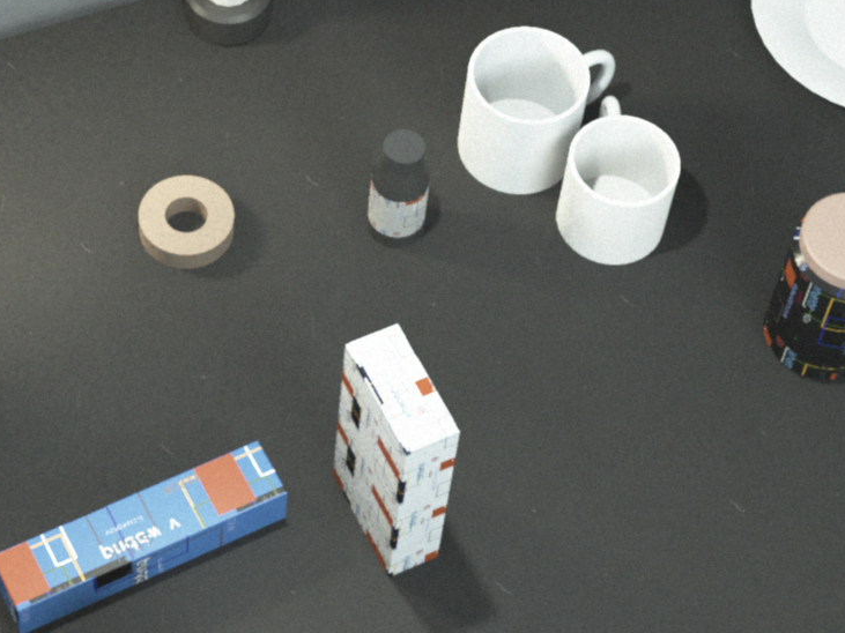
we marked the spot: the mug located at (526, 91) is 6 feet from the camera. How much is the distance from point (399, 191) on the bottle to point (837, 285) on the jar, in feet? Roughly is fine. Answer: 1 foot
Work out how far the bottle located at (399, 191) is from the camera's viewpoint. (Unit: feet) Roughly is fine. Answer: 6 feet
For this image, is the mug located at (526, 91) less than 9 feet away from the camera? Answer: Yes
